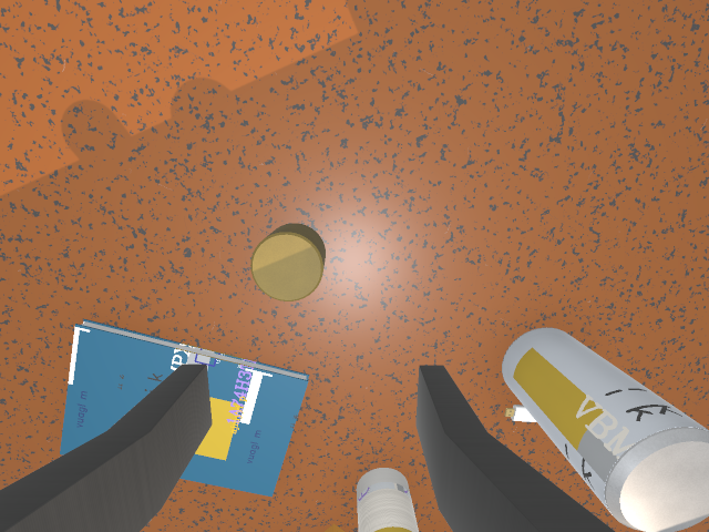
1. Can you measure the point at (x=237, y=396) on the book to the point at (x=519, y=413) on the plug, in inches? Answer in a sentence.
That's roughly 9.5 inches.
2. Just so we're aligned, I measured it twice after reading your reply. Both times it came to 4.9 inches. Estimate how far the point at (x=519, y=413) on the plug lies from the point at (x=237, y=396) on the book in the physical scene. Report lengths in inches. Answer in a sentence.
You said it's 4.9 inches.
